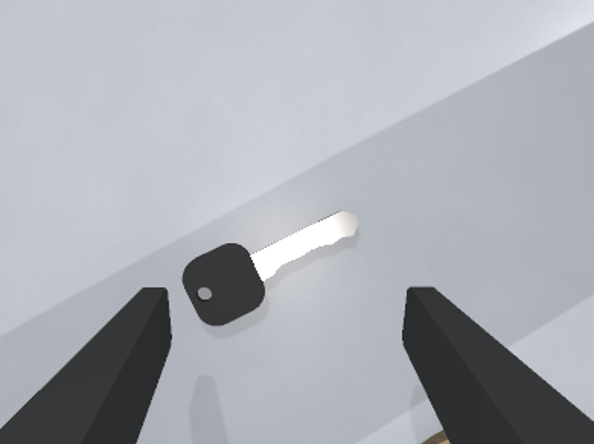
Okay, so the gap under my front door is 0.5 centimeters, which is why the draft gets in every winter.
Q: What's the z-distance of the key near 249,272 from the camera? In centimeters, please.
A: 10.8 centimeters
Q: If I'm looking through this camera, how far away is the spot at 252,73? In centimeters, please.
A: 10.8 centimeters
